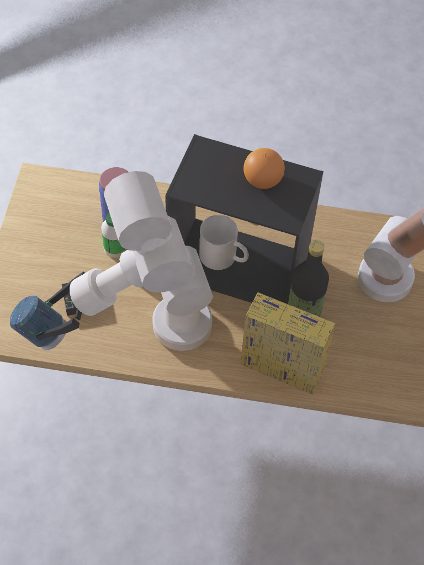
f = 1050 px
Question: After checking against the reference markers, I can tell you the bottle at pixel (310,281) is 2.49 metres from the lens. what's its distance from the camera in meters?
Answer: 2.49 metres

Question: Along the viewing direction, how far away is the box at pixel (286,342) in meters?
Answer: 2.45 metres

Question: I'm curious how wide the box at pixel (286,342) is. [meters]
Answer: 0.21 metres

